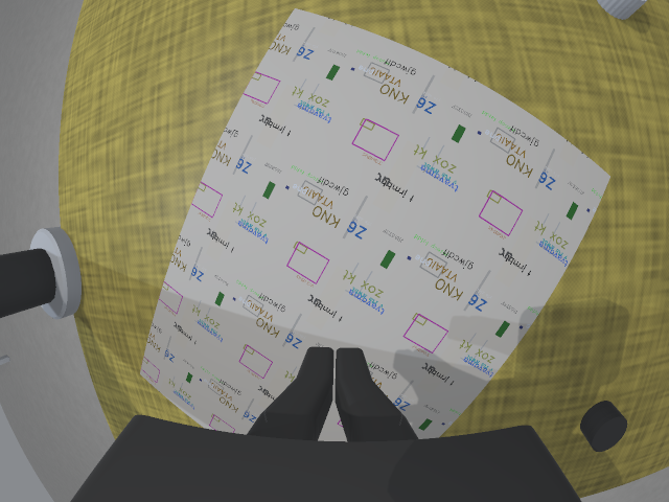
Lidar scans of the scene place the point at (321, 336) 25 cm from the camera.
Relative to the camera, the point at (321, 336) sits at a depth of 25 cm.
